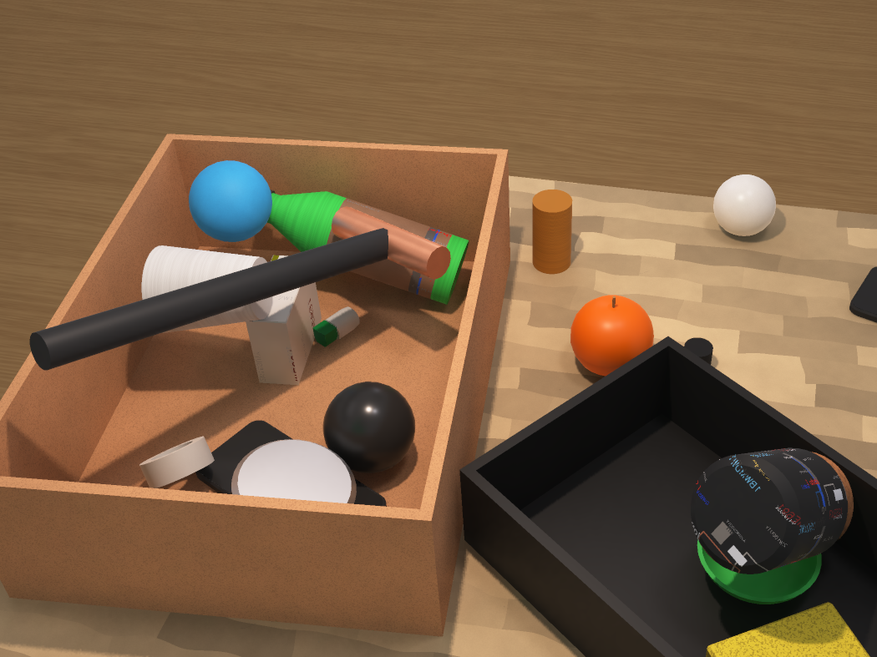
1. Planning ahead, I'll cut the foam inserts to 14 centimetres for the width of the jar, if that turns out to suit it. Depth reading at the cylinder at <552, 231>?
99.6 centimetres
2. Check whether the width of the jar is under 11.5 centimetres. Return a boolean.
true
